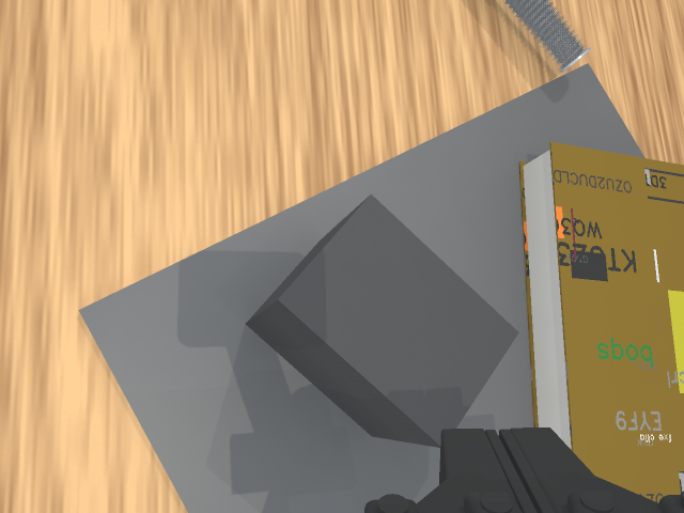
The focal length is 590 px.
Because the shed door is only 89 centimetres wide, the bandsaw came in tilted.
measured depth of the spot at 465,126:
25.3 centimetres
